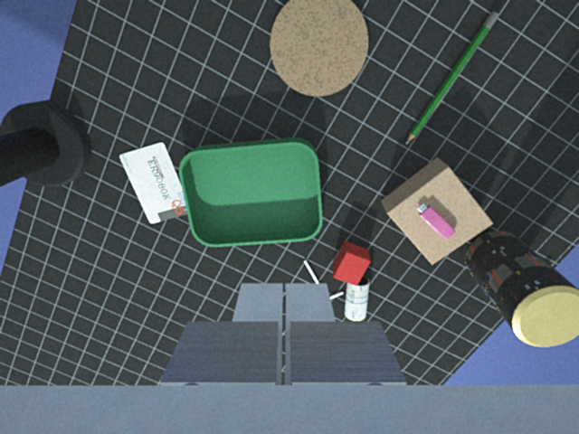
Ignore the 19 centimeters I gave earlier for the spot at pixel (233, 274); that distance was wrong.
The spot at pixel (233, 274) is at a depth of 47.9 centimeters.
